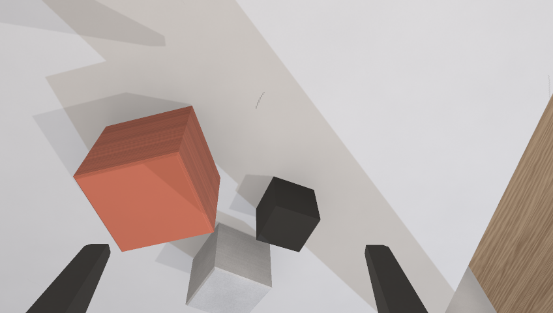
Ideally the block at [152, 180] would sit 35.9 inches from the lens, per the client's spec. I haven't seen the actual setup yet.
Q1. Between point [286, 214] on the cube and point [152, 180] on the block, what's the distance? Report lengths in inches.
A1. 3.2

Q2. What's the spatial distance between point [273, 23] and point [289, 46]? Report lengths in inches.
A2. 0.6

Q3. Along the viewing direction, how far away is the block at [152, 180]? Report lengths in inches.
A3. 7.3

